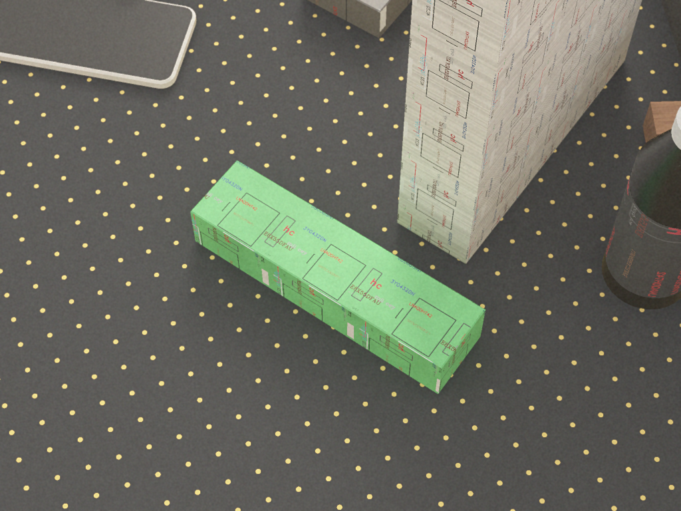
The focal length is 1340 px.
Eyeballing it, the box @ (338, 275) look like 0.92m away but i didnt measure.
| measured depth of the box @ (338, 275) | 0.818m |
